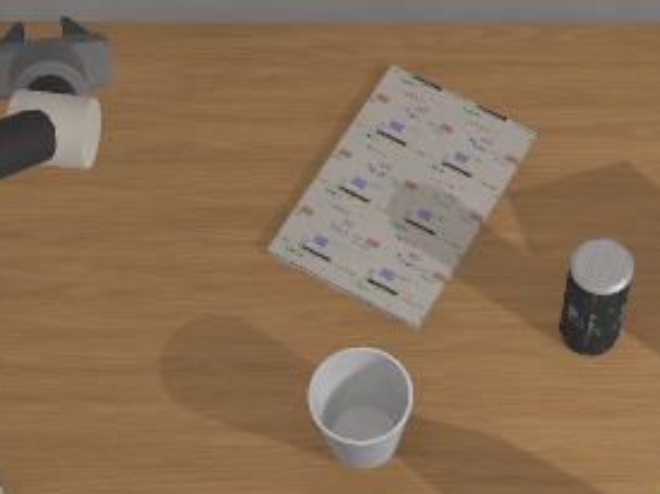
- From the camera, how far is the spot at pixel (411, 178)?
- That's 1.64 m.
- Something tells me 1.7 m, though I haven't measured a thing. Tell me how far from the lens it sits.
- Roughly 1.64 m.
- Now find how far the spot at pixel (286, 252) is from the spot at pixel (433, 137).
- It comes to 0.18 m.
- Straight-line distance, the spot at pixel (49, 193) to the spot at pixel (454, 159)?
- They're about 0.38 m apart.
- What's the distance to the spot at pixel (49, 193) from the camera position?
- It's about 1.66 m away.
